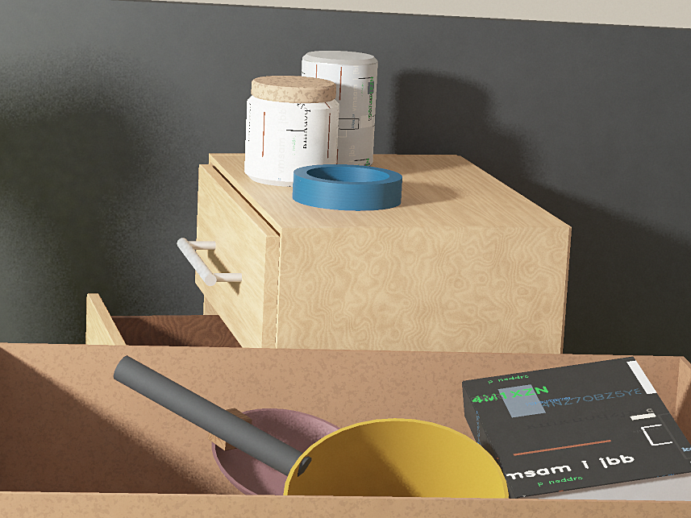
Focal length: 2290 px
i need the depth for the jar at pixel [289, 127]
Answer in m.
2.13 meters
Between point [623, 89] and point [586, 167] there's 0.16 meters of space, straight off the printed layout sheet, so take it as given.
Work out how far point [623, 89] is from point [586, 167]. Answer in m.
0.16 meters
